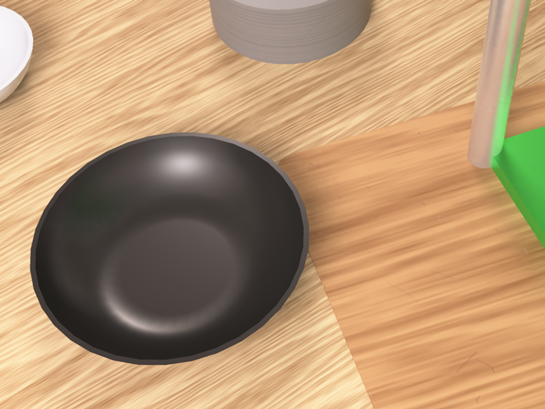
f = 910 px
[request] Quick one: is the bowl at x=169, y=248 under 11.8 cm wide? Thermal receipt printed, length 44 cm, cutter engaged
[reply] No.
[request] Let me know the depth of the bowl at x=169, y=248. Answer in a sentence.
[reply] The bowl at x=169, y=248 sits about 53 cm away.
